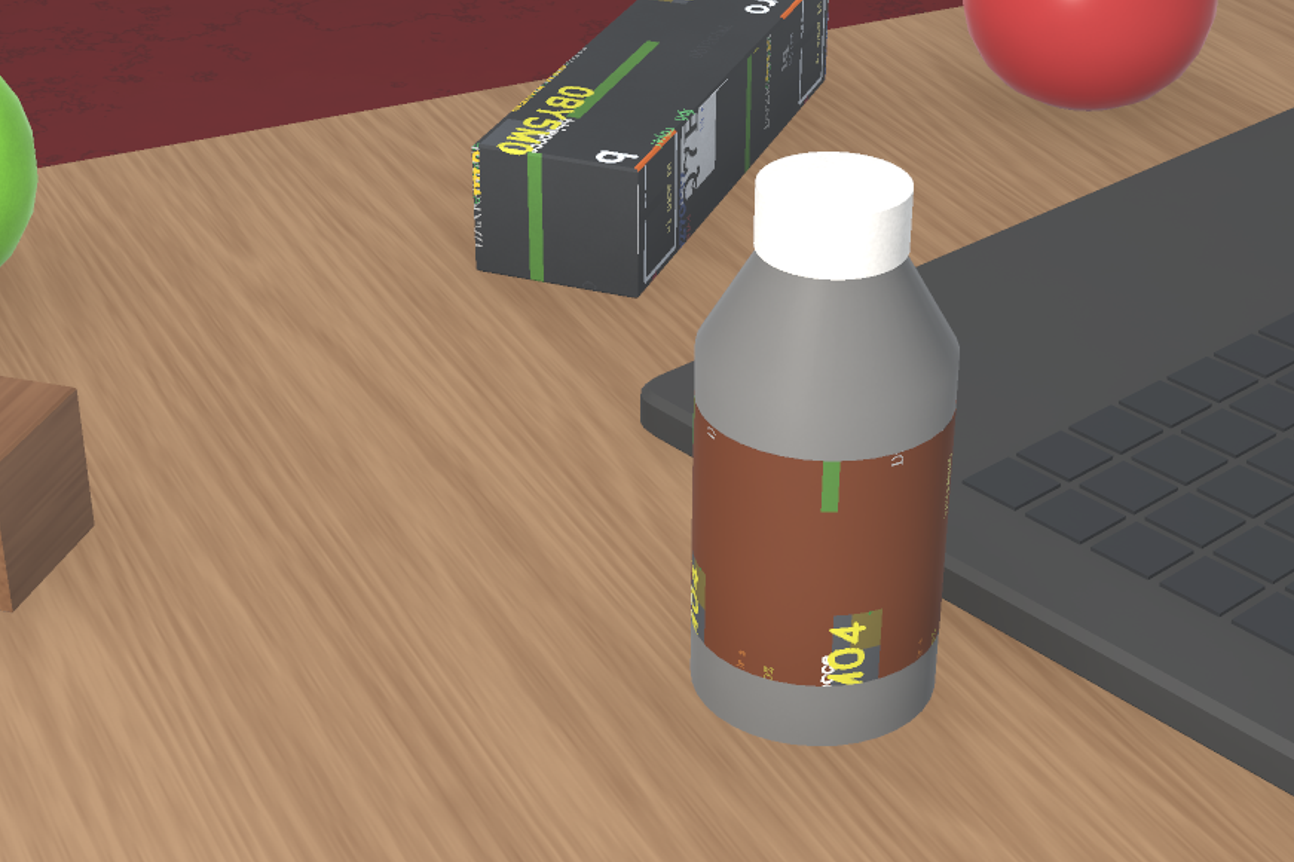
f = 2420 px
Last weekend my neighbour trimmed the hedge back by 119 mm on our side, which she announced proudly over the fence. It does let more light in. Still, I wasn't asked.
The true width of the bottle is 51 mm.
